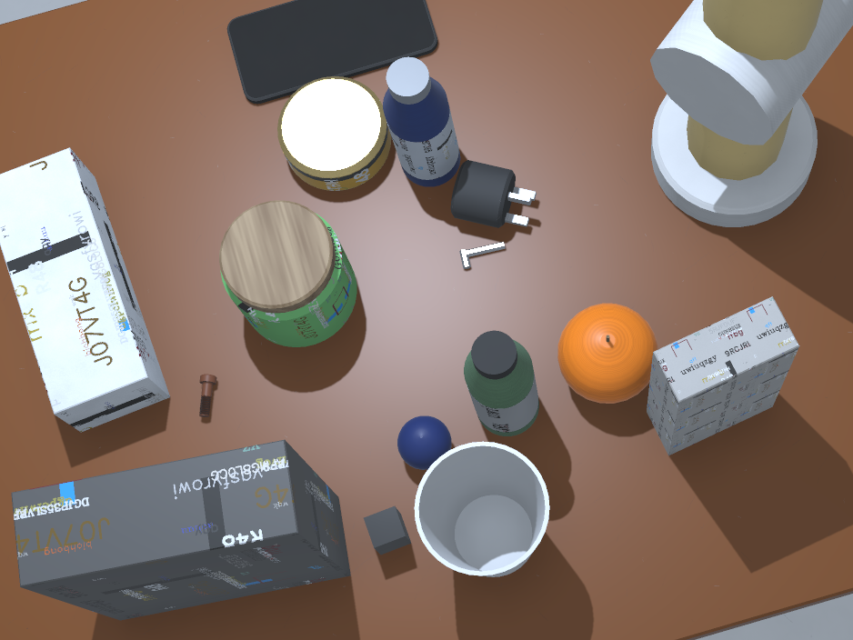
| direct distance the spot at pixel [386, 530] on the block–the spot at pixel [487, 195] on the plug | 26.2 cm. |
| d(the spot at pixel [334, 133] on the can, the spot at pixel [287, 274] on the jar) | 14.8 cm. |
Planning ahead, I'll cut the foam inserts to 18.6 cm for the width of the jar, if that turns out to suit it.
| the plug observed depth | 115.3 cm. |
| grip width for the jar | 8.5 cm. |
